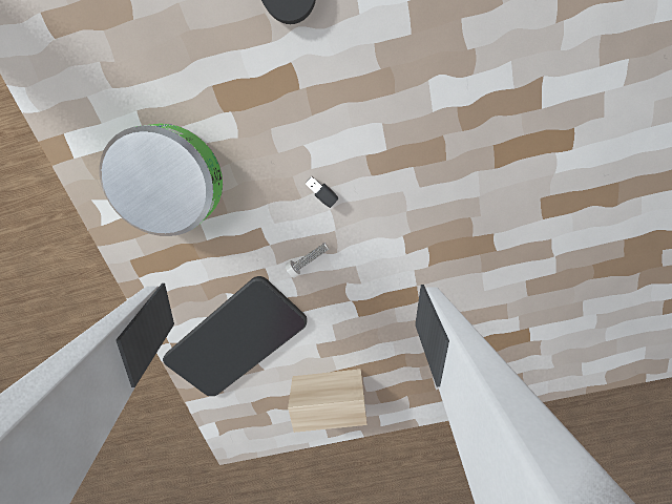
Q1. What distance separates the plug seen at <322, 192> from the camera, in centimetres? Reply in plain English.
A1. Looks like 29.4 cm.

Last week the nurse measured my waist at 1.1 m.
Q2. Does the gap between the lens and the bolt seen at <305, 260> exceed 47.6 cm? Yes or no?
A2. No

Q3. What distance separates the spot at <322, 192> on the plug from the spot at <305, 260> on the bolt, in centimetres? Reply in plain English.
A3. I get 6.5 cm.

